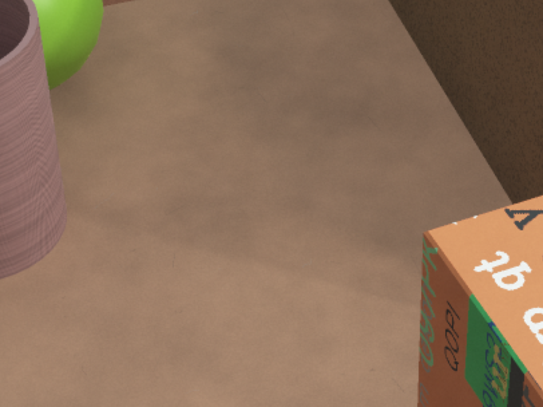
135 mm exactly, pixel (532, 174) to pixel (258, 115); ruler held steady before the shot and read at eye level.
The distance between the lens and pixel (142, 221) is 712 mm.
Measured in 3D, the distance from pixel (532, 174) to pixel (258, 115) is 135 mm.
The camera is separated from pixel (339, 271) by 687 mm.
